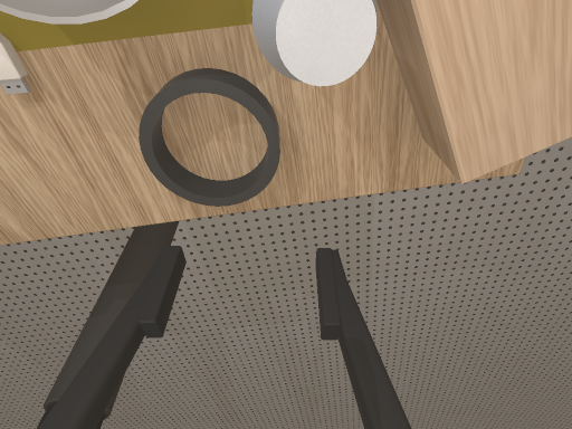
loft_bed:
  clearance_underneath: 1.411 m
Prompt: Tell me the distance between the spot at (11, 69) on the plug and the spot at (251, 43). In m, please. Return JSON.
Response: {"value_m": 0.145}

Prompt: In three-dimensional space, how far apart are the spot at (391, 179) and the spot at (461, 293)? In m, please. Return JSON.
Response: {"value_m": 1.321}

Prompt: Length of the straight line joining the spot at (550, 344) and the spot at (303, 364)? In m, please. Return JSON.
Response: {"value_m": 1.267}

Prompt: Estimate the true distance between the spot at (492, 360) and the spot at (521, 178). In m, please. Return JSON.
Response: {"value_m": 1.208}

